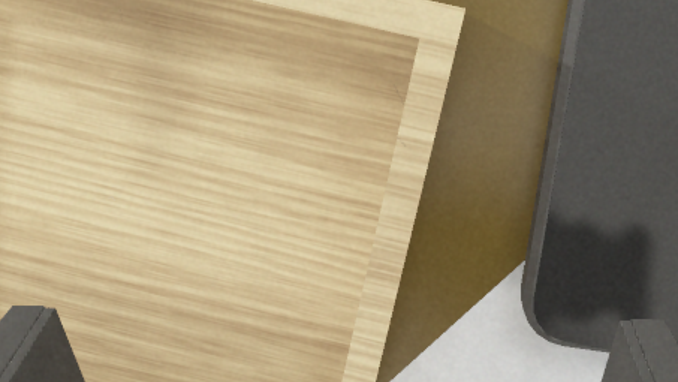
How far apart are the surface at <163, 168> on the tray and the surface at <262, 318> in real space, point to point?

approximately 41 millimeters

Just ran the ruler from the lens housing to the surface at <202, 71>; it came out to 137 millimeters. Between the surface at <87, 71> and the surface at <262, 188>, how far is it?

approximately 46 millimeters

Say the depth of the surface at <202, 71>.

137 millimeters

